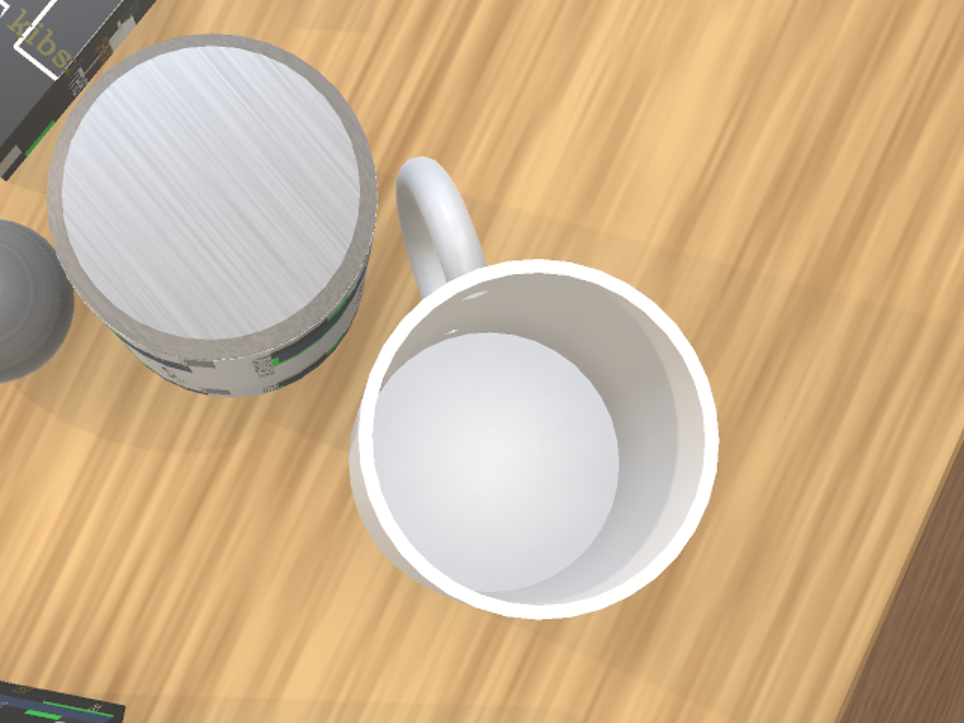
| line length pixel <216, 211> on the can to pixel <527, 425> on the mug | 13.9 cm |
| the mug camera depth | 49.8 cm |
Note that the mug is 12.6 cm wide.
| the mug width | 12.6 cm |
